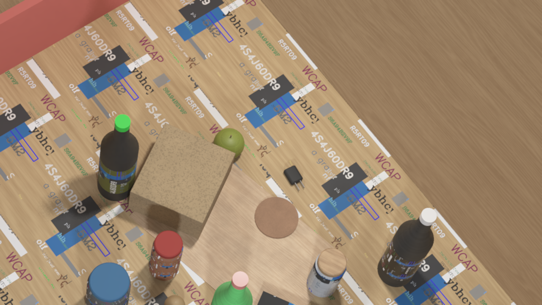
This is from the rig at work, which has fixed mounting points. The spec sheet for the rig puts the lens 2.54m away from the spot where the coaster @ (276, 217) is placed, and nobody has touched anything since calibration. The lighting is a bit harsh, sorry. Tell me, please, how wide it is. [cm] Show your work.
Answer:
Distance from the camera ≈ 254.0 cm (as stated)
Edge pixels: (254, 217), (298, 217)
Span in pixels = 298 - 254 = 44 px
Focal length ≈ 1470 px
Actual span = distance from the camera · span in pixels / focal length = 254.0 · 44 / 1470 = 7.6 cm
